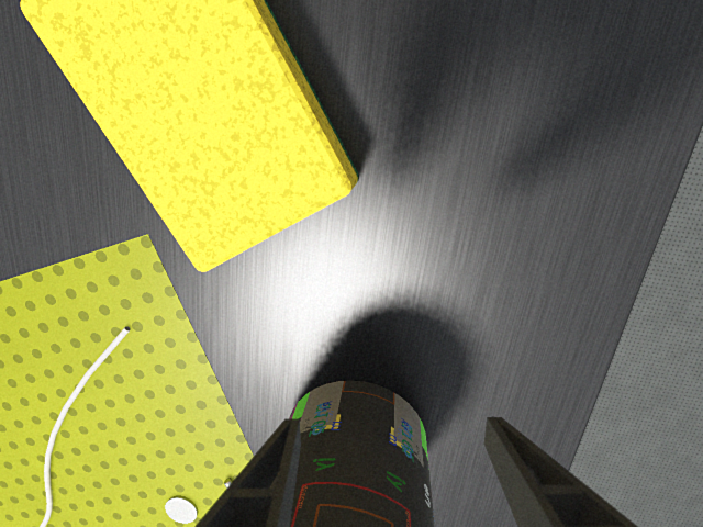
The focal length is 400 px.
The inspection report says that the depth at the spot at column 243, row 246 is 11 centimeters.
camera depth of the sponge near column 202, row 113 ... 10 centimeters
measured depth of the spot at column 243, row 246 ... 11 centimeters
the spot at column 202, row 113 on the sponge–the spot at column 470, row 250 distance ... 9 centimeters
